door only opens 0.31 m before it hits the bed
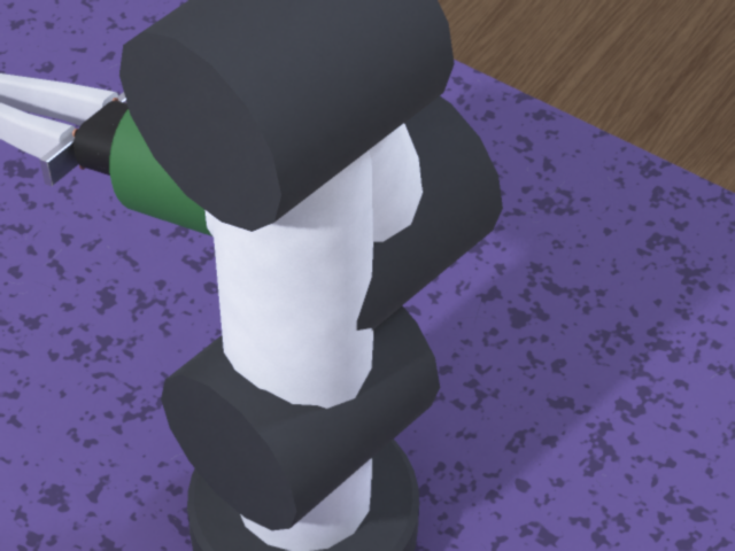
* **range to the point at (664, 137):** 2.259 m.
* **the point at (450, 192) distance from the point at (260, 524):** 0.206 m.
